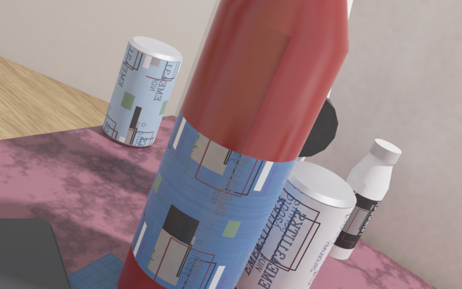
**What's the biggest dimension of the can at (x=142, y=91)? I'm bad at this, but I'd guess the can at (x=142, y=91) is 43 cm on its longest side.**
13.2 cm, roughly.

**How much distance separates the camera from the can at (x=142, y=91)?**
Its depth is about 57.6 cm.

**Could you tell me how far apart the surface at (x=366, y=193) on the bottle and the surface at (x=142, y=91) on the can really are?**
That's roughly 27.5 cm.

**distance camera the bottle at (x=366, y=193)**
The depth is 52.3 cm.

